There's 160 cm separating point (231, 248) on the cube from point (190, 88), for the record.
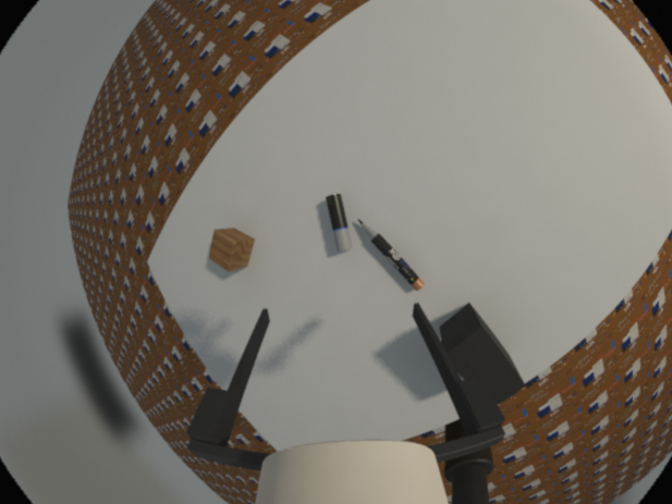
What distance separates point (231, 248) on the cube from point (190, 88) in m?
1.6 metres
